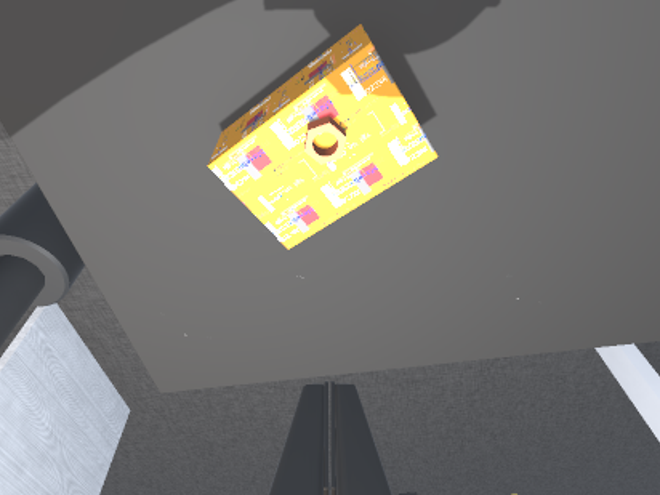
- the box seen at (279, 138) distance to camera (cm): 29.7
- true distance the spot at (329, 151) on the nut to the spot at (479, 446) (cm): 235.5
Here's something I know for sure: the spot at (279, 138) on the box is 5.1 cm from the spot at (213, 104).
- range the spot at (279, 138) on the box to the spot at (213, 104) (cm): 5.1
